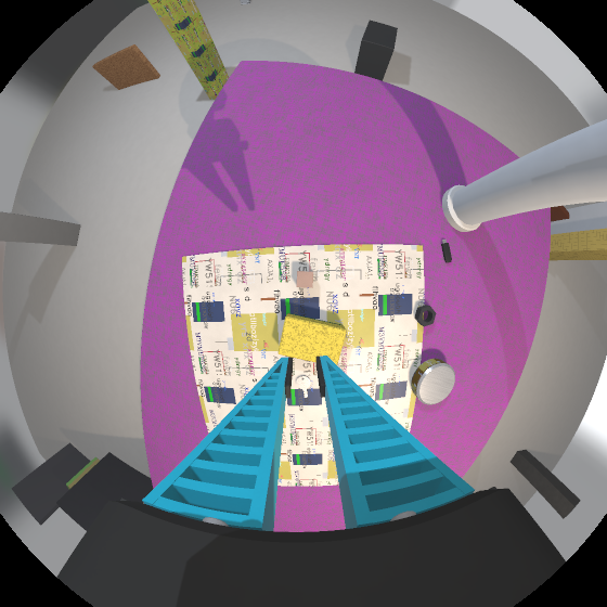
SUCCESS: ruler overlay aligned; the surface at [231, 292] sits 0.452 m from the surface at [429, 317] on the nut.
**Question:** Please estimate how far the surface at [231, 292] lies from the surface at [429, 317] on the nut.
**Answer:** 0.452 m

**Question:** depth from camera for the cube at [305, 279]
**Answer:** 0.448 m

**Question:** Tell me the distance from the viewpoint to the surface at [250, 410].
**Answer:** 0.111 m

